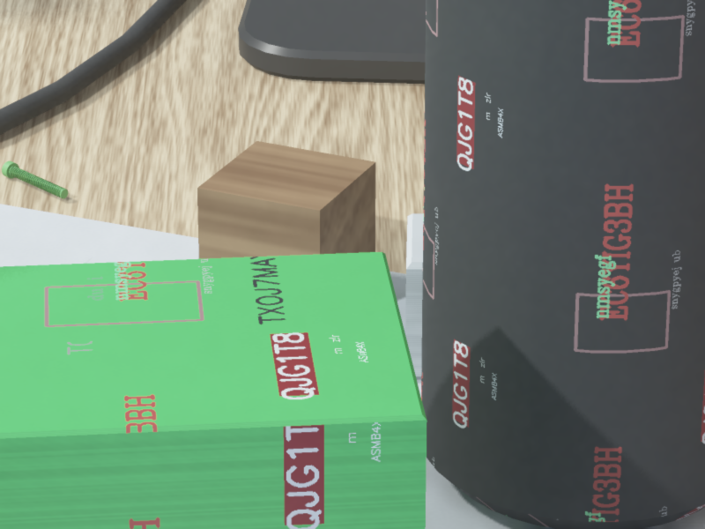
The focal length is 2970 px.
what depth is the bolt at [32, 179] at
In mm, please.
841

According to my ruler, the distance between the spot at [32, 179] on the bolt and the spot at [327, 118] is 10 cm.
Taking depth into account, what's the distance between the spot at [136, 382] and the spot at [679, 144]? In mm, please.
136

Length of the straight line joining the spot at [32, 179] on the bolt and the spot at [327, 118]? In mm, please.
100

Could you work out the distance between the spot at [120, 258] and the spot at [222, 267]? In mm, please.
197

